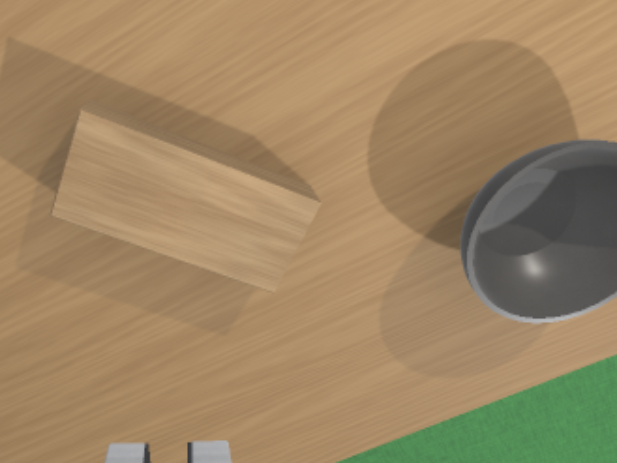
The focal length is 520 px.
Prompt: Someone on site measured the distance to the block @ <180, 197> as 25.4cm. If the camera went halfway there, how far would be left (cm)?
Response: 12.7cm

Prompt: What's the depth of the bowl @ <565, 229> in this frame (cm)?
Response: 33.8cm

